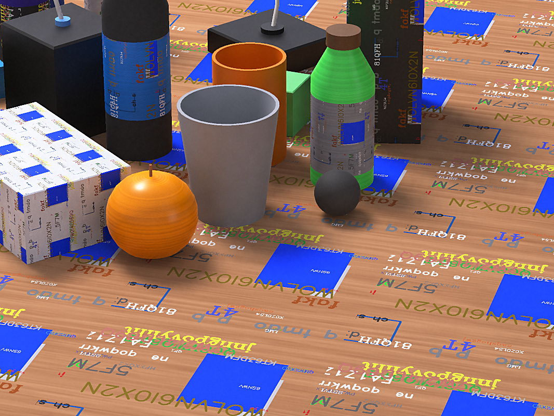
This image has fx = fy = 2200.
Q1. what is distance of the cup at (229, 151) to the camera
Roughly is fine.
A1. 1.8 m

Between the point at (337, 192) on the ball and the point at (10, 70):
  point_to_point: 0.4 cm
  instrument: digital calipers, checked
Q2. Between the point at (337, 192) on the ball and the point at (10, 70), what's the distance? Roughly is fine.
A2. I think there's been a mix-up: it looks like 0.4 m, not 0.4 cm.

